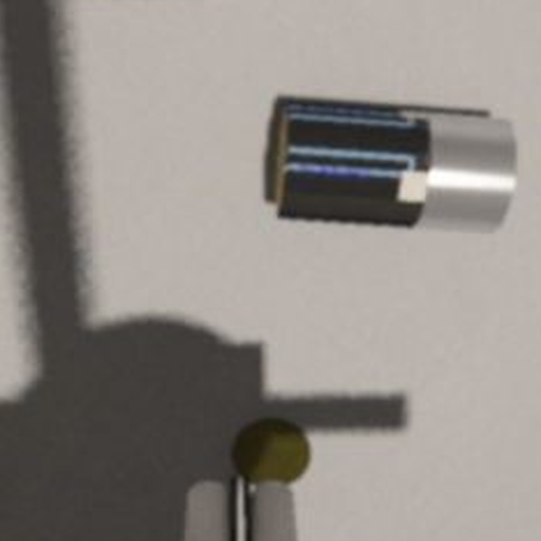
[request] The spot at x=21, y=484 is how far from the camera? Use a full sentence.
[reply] The camera is separated from the spot at x=21, y=484 by 10 inches.
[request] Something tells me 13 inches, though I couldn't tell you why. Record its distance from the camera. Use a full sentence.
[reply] Along the camera's viewing axis, the spot at x=21, y=484 is 10 inches out.
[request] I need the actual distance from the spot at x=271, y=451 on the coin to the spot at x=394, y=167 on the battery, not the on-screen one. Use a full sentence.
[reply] The vector from the spot at x=271, y=451 on the coin to the spot at x=394, y=167 on the battery has a length of 4 inches.
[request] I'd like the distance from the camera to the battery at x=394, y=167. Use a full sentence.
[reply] The depth of the battery at x=394, y=167 is 8 inches.
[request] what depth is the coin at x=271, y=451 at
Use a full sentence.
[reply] The coin at x=271, y=451 has a depth from the camera of 10 inches.
